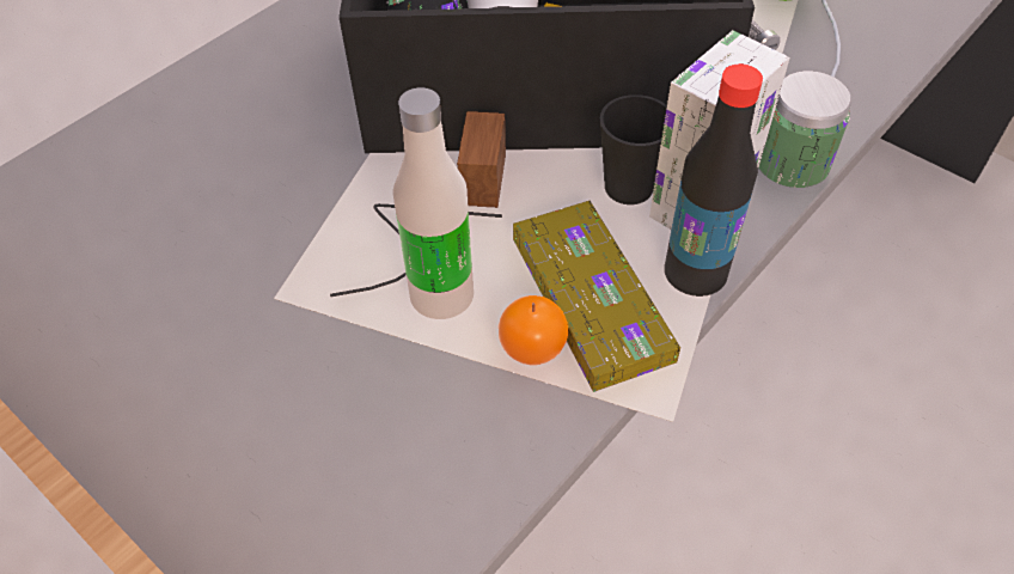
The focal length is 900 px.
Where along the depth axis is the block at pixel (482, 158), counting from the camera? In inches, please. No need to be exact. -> 34 inches
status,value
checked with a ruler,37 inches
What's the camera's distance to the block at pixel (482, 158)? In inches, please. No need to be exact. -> 37 inches
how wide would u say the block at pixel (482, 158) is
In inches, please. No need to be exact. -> 2 inches
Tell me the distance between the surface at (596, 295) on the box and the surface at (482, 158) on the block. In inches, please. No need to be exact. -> 8 inches
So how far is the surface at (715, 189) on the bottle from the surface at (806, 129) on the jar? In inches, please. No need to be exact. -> 8 inches
